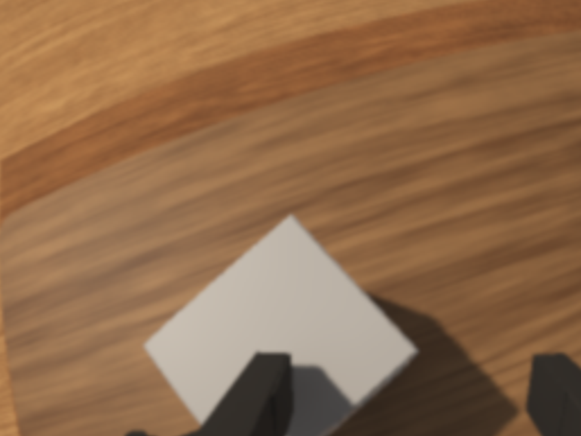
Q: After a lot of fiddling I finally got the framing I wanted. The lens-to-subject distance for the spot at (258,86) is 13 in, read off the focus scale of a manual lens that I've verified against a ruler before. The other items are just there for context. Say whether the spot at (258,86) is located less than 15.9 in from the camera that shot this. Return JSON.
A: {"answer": true}
